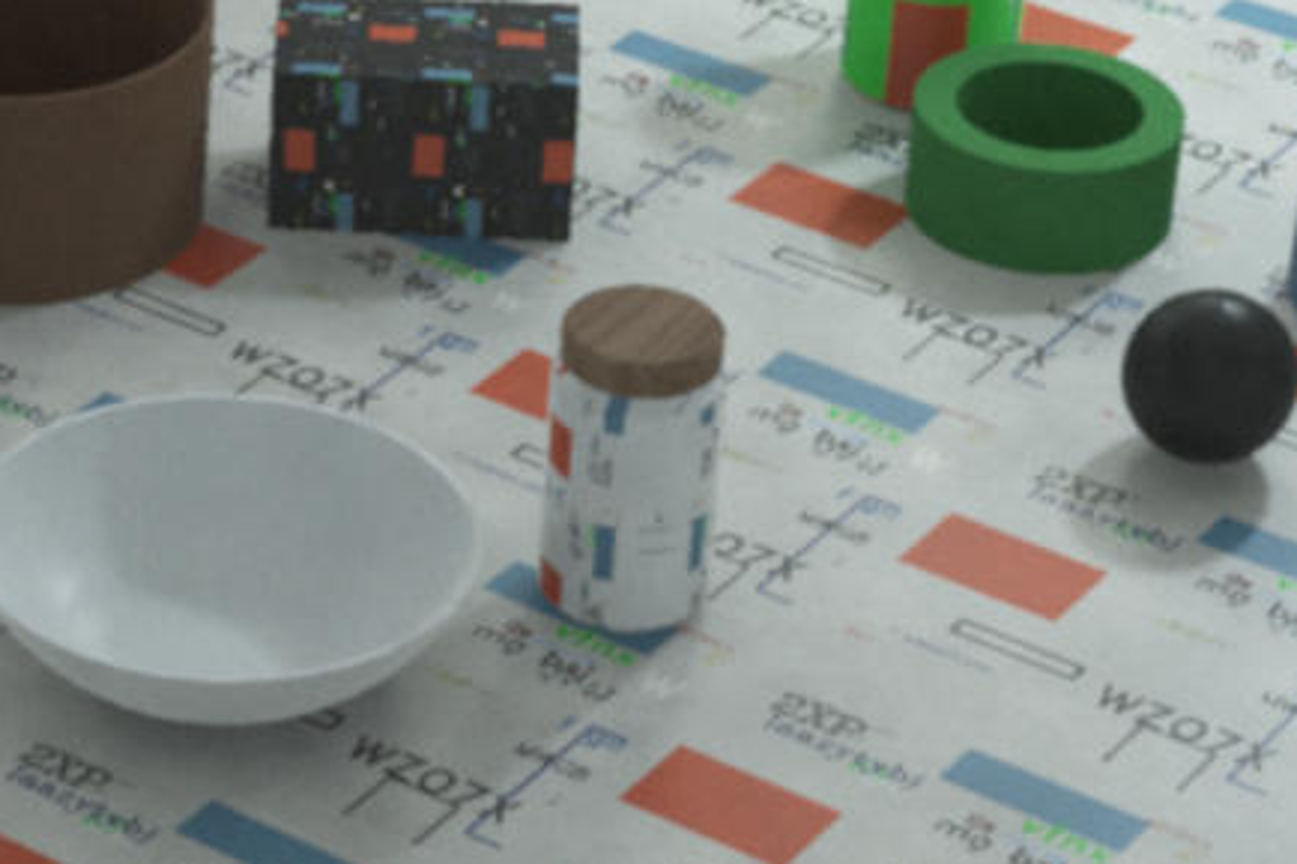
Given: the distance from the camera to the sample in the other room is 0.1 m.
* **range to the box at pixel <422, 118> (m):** 2.17
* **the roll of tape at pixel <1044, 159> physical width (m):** 0.1
